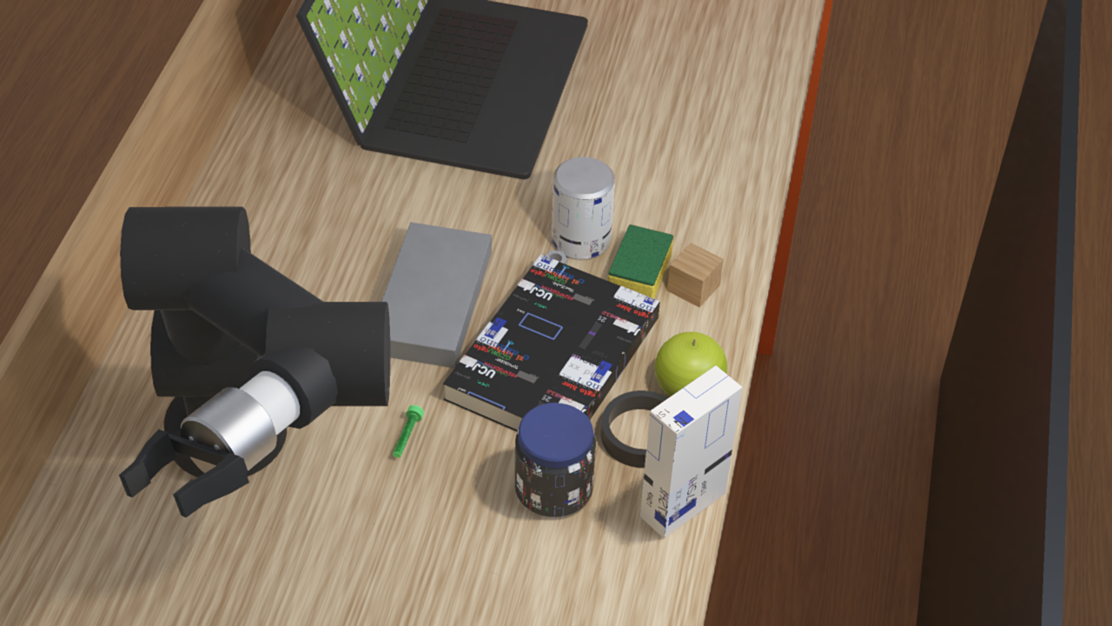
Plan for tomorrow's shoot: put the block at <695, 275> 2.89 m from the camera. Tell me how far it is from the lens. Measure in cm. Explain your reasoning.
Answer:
Physical size: about 6.6 cm
Edges: (672, 263), (718, 287)
Size in pixels = sqrt((718 - 672)^2 + (287 - 263)^2) = 52 px
Focal length: about 1750 px
Distance from the camera = focal length * physical size / size in pixels = 1750 * 6.6 / 52 = 222.1 cm
